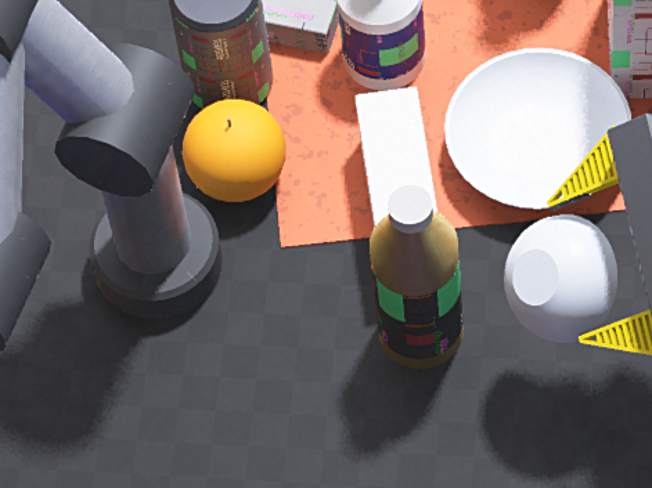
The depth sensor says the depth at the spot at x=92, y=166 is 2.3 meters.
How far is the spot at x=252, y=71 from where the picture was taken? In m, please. It's 2.5 meters away.
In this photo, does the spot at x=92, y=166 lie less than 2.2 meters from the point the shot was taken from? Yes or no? no
